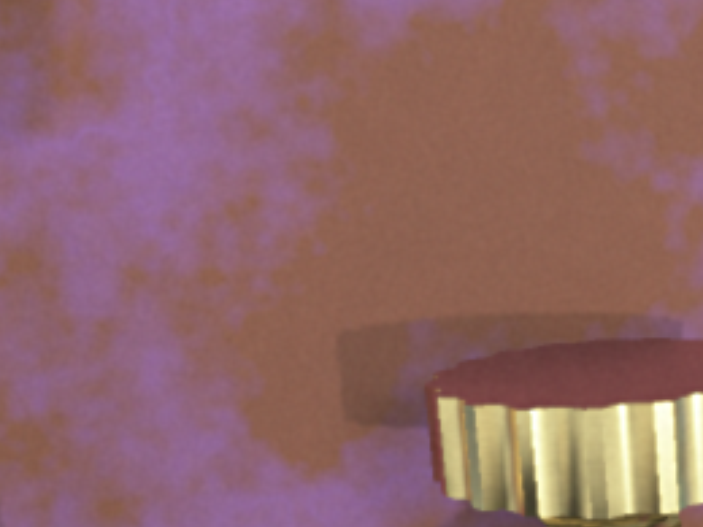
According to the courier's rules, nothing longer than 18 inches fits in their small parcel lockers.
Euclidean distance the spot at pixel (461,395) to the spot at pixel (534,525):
1.4 inches.
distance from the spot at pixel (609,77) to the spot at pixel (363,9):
1.2 inches.
